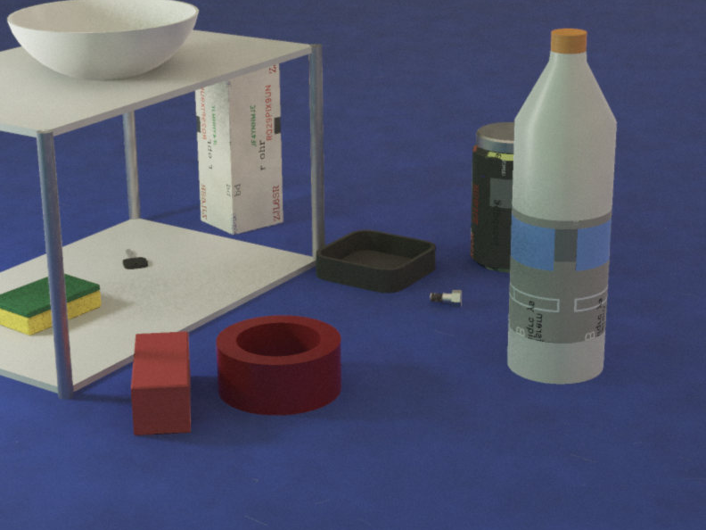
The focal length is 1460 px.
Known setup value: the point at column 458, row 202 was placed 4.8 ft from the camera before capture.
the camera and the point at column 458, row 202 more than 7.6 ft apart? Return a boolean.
False
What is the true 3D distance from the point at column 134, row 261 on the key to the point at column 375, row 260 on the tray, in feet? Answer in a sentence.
The distance from the point at column 134, row 261 on the key to the point at column 375, row 260 on the tray is 0.7 ft.
